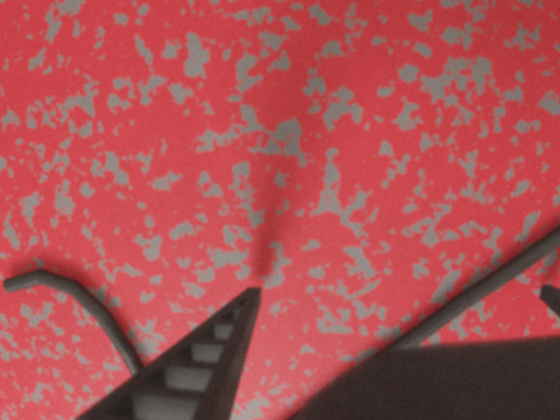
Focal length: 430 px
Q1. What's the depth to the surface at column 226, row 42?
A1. 11.6 centimeters.

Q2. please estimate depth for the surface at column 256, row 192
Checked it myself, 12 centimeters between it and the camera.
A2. 12 centimeters.

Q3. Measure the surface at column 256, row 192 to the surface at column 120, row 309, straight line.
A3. 5.9 centimeters.

